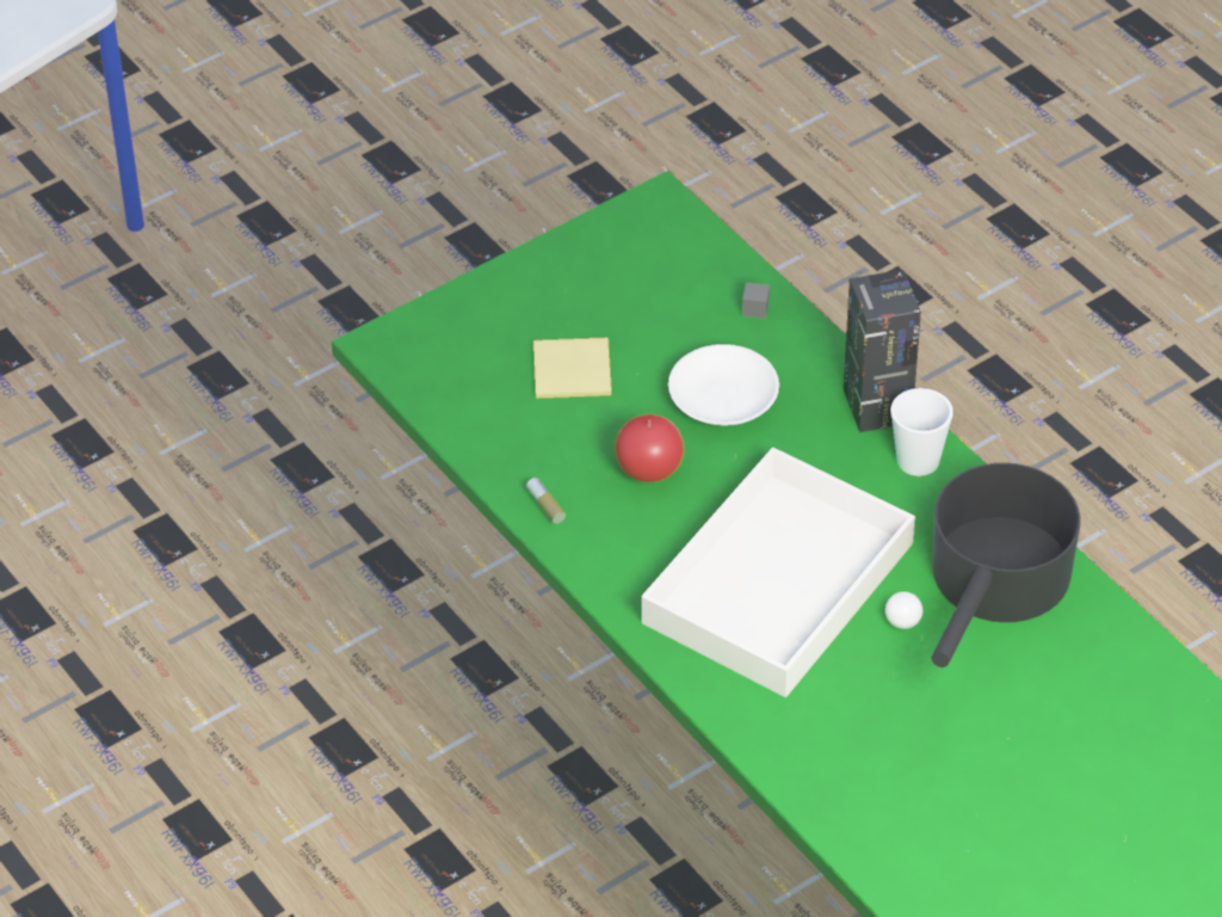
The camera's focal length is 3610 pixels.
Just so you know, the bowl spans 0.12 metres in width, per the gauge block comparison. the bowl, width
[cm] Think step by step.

Actual size ≈ 12.0 cm (as stated)
No estimate is needed, so the answer is 12.0 cm.
